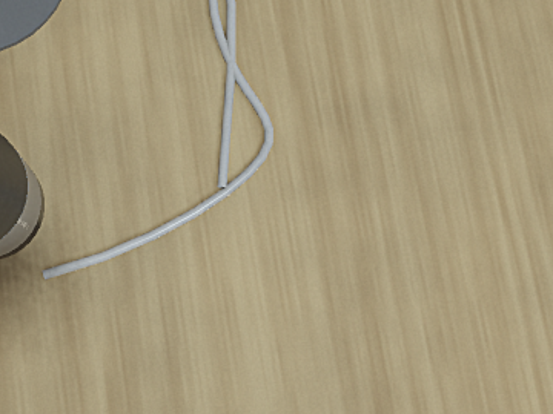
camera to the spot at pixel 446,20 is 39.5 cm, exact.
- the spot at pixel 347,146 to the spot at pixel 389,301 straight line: 6.7 cm
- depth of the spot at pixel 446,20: 39.5 cm
